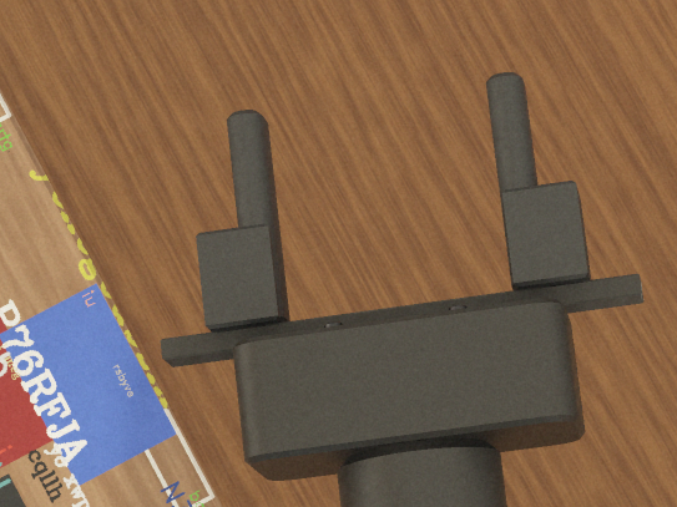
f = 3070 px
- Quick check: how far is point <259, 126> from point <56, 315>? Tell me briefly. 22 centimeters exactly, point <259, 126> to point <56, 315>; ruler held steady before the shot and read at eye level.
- Taking depth into account, point <259, 126> and point <56, 315> are 22 centimeters apart.
